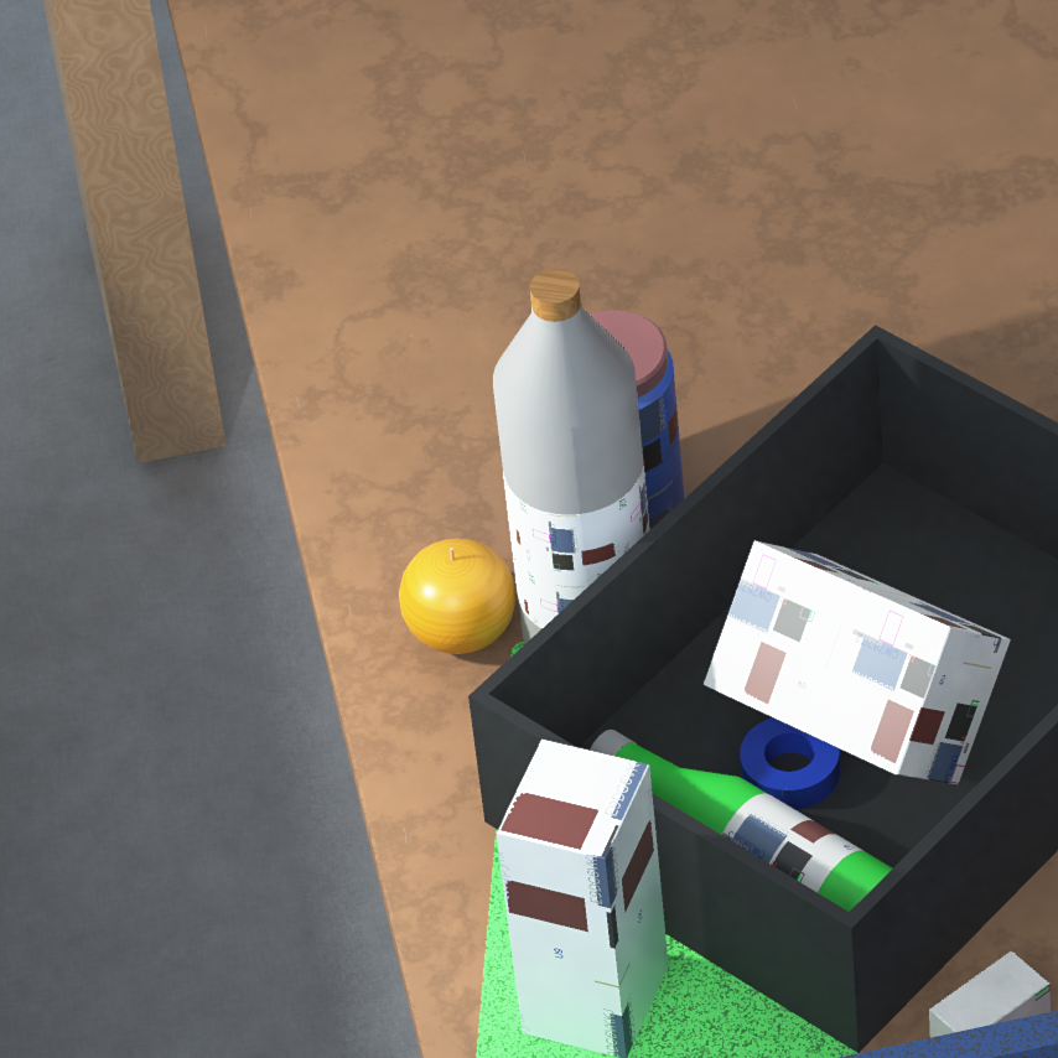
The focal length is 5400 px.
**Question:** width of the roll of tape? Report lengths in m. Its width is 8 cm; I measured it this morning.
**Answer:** 0.08 metres.

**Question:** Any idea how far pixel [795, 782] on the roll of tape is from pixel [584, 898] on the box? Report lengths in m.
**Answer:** ~0.32 metres.

